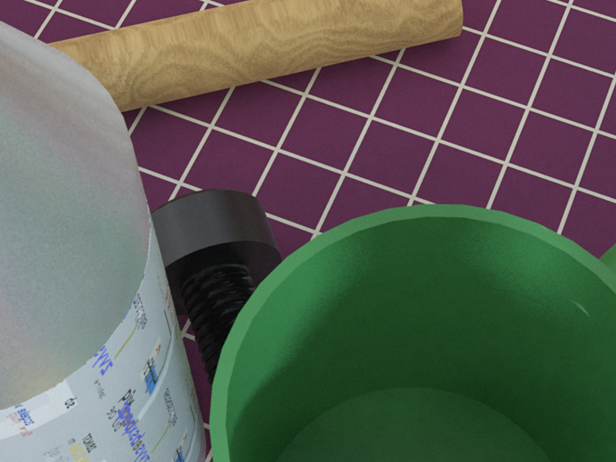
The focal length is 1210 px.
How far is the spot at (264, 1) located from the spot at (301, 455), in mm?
138
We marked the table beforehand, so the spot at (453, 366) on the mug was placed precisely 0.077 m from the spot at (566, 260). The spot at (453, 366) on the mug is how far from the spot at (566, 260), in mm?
77
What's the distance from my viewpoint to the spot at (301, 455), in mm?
325
